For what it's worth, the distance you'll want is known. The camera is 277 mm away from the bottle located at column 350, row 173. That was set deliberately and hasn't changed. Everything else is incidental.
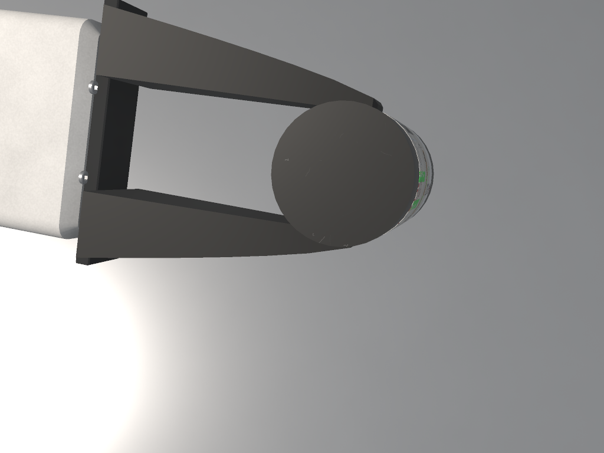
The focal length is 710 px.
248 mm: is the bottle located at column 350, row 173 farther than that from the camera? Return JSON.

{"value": true}

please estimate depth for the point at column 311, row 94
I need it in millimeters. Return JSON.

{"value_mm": 334}

